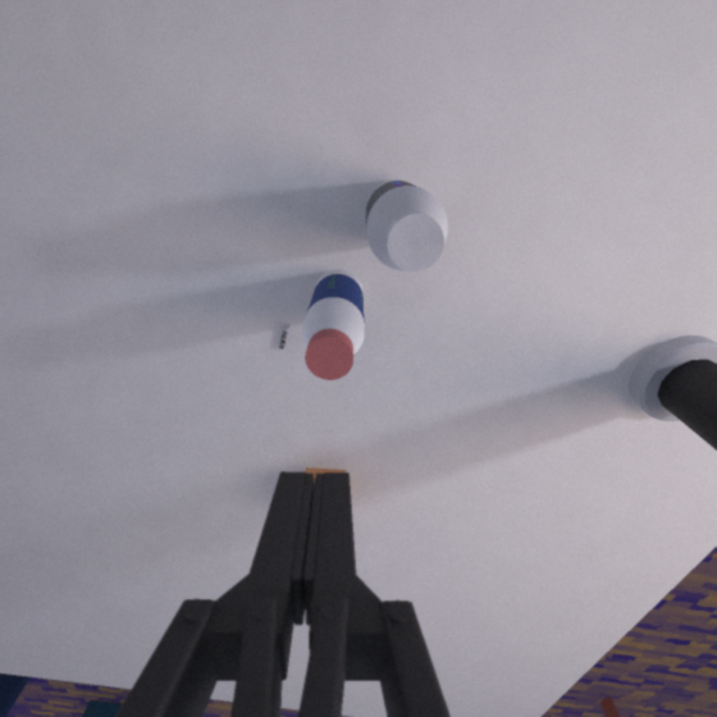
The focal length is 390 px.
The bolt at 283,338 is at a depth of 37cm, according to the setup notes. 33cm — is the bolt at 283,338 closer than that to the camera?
nope
